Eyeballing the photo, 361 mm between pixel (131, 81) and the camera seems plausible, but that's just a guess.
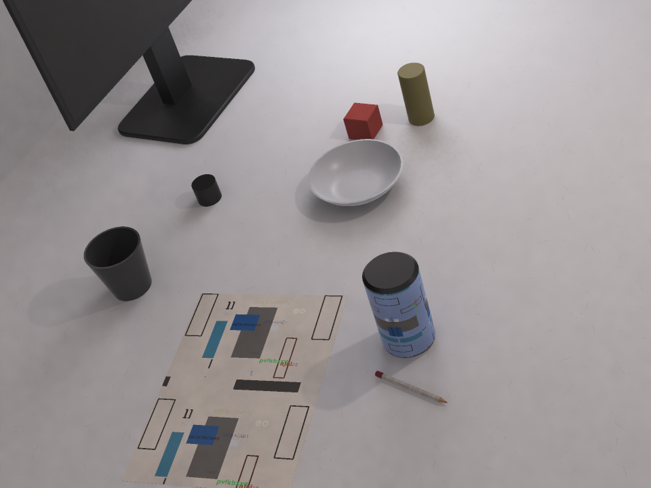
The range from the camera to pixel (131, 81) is 1872 mm.
